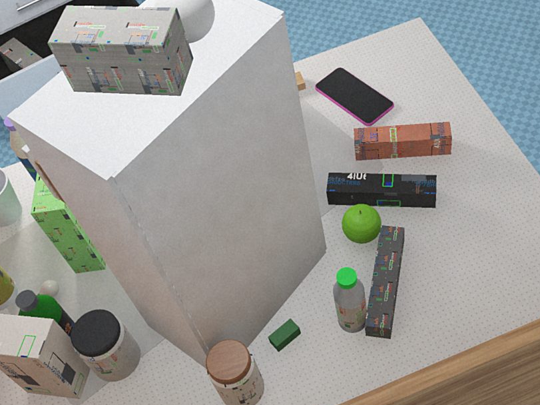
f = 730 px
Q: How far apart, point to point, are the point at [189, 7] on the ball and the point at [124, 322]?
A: 635 millimeters
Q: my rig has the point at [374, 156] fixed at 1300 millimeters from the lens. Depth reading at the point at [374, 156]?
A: 1300 millimeters
